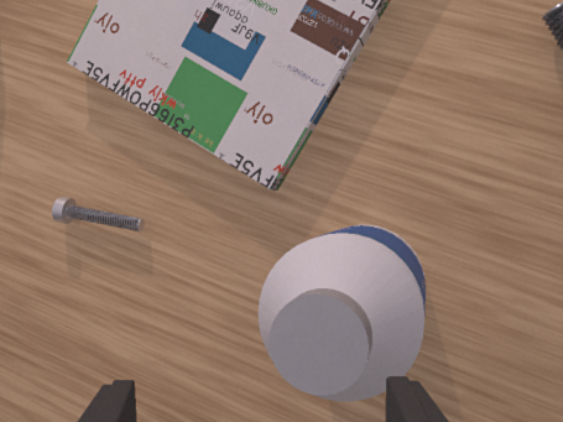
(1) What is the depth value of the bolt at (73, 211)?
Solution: 34.6 centimetres.
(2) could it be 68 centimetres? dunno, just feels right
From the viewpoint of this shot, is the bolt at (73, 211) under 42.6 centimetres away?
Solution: Yes.
